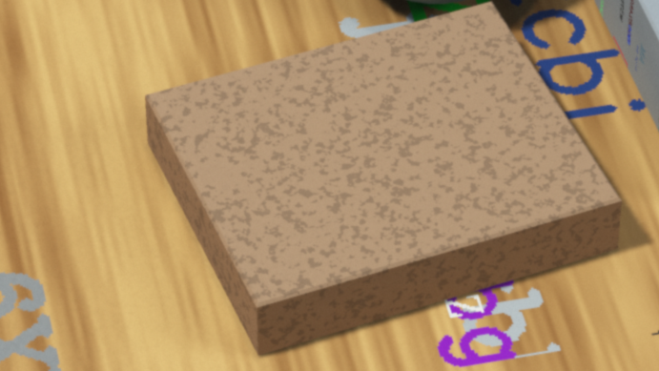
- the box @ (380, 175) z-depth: 35 inches
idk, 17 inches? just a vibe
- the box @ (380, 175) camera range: 35 inches
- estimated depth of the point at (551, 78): 37 inches
